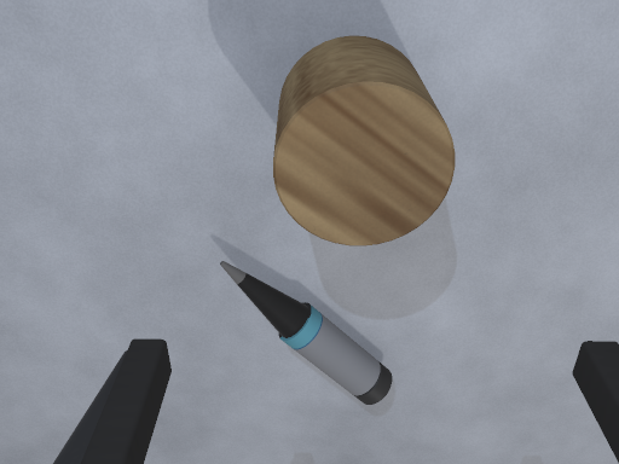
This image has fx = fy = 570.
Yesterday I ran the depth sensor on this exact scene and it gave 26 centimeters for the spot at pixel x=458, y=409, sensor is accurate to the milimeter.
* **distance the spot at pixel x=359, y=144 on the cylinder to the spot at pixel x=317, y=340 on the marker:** 10 centimeters.
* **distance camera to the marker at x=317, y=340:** 21 centimeters.
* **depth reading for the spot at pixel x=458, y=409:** 26 centimeters.
